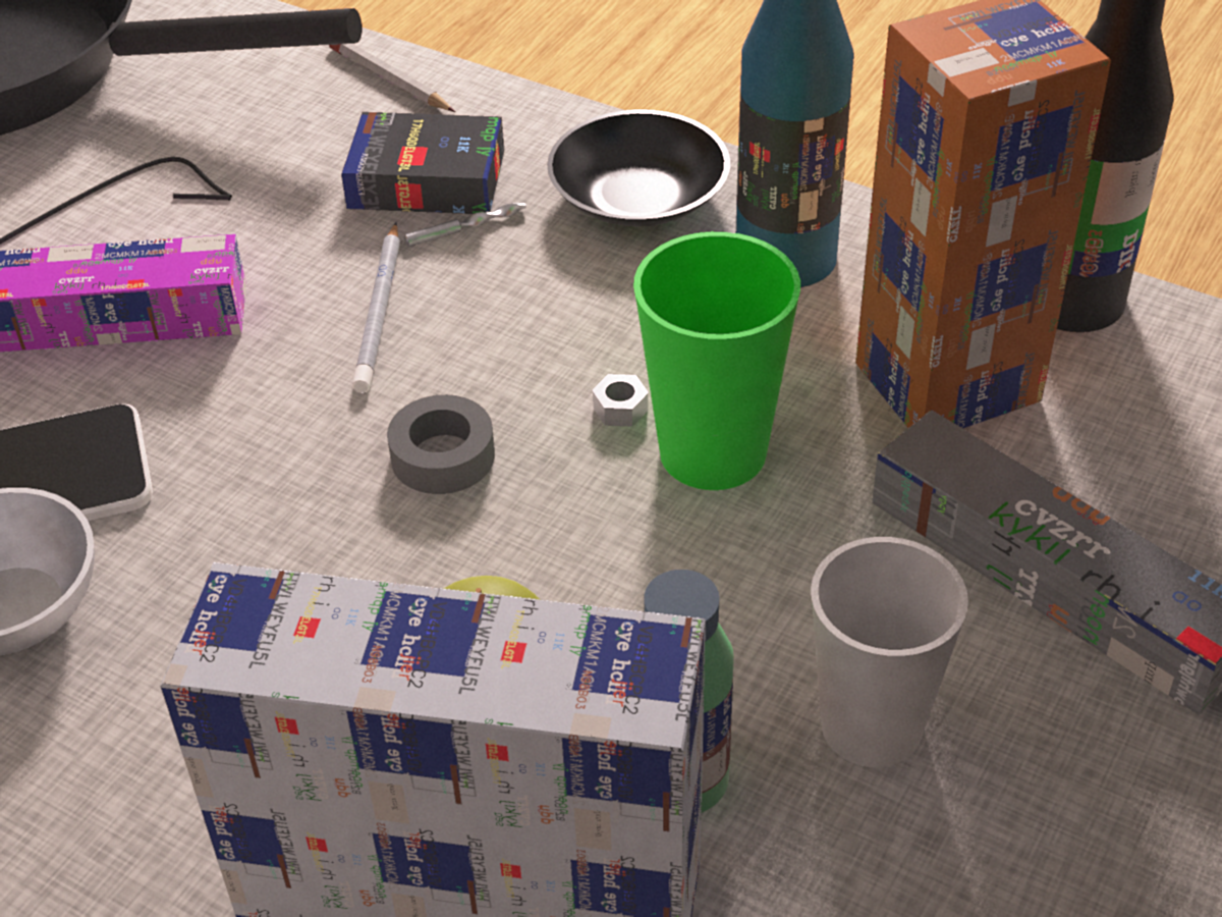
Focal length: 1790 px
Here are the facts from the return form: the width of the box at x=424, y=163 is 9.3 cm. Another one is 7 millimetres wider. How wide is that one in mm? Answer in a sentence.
That would be 100 millimetres.
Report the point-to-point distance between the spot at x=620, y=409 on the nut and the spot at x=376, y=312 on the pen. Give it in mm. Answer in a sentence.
The spot at x=620, y=409 on the nut and the spot at x=376, y=312 on the pen are 162 millimetres apart.
